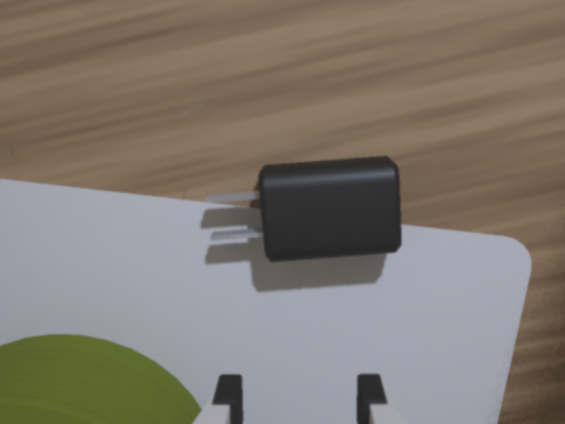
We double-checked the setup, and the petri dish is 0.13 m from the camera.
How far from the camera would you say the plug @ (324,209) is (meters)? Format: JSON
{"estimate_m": 0.19}

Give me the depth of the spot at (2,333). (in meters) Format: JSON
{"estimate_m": 0.22}

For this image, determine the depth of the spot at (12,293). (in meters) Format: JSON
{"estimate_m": 0.22}

